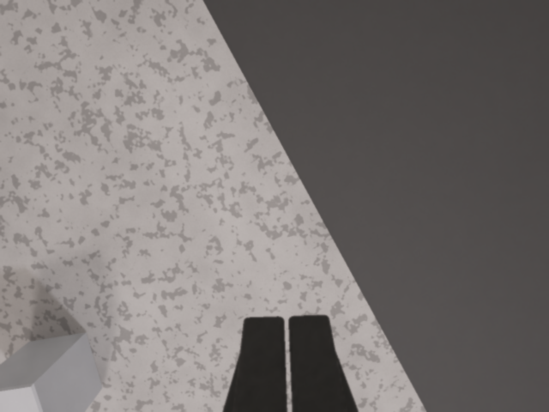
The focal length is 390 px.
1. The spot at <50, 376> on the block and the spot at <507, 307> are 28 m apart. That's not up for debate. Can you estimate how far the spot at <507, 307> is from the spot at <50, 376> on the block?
It looks closer to 28.4 centimeters, so I'd double-check that 28 m.
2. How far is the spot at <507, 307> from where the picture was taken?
25.1 centimeters
